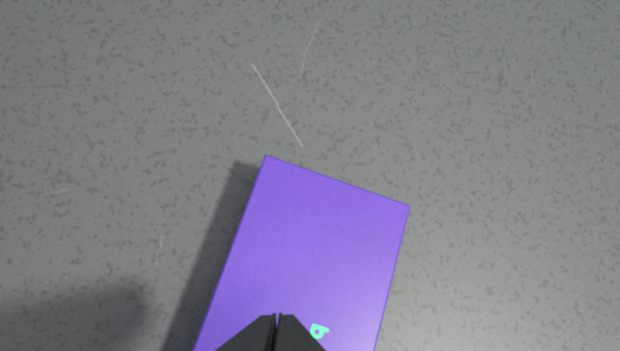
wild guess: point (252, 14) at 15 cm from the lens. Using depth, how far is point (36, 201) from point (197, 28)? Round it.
Roughly 12 cm.
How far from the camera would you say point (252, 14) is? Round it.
Roughly 29 cm.
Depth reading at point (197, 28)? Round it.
Roughly 28 cm.
